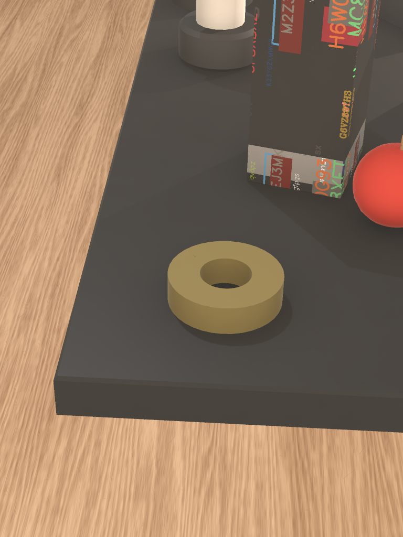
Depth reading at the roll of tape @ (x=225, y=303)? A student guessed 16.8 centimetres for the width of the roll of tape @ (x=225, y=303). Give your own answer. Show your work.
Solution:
Physical span ≈ 6.9 cm
Edge pixels: (168, 287), (283, 287)
Span in the image = 283 - 168 = 115 px
Focal length ≈ 1000 px
Depth = focal length · physical span / span in the image = 1000 · 6.9 / 115 = 60.0 cm
